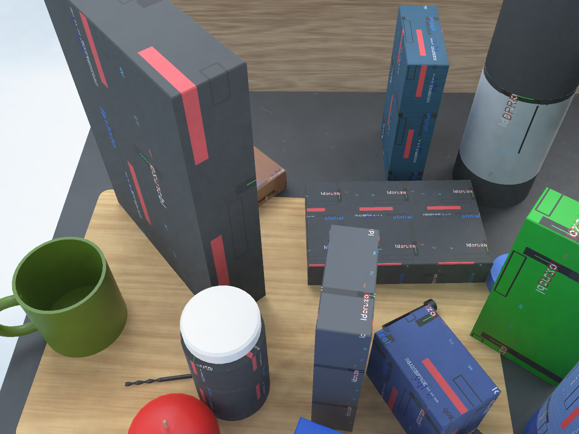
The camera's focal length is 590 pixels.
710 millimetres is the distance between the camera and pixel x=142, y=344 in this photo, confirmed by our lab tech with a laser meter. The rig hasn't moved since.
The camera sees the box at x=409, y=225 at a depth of 761 millimetres.
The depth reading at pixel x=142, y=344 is 710 millimetres.
